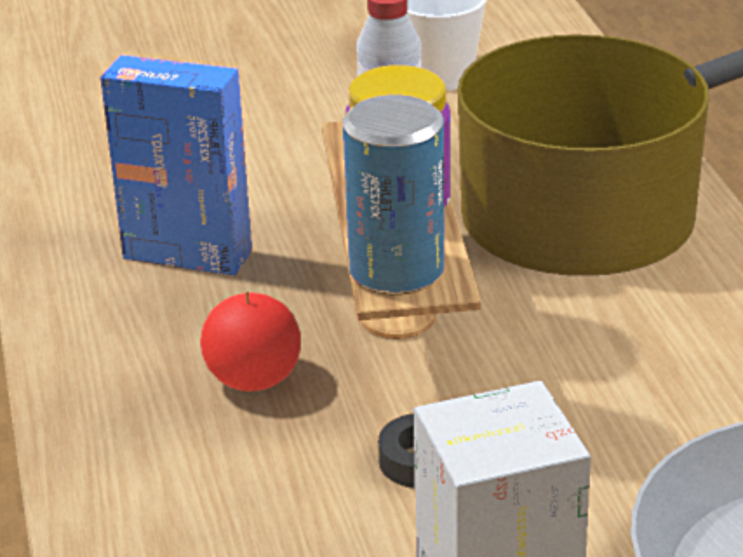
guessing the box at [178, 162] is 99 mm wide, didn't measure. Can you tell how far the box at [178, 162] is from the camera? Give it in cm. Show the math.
True size: about 10.5 cm
Endpoints: (111, 170), (245, 160)
Apparent size = sqrt((245 - 111)^2 + (170 - 160)^2) = 134 px
Focal length: about 1830 px
Depth = focal length * true size / apparent size = 1830 * 10.5 / 134 = 143.4 cm
